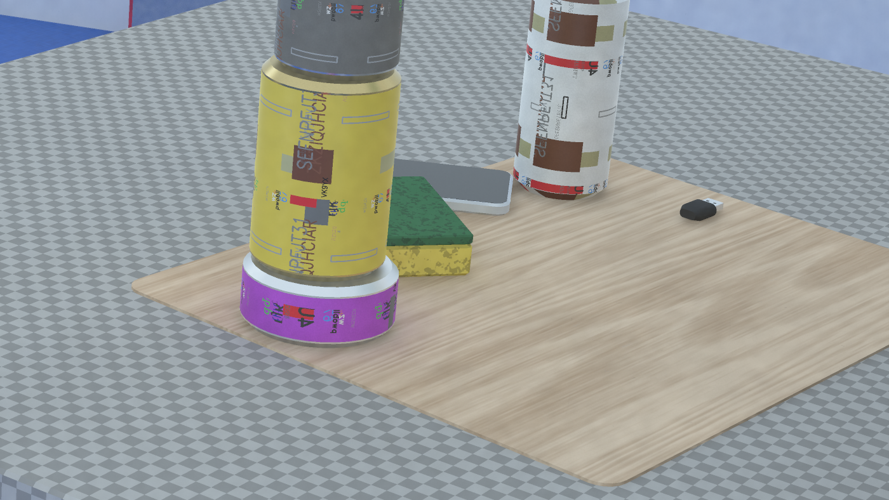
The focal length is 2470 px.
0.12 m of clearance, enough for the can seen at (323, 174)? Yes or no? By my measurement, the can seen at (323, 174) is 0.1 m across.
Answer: Yes.
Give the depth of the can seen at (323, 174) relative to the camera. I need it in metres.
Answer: 1.76 m.
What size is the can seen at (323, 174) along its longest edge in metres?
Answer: 0.15 m.
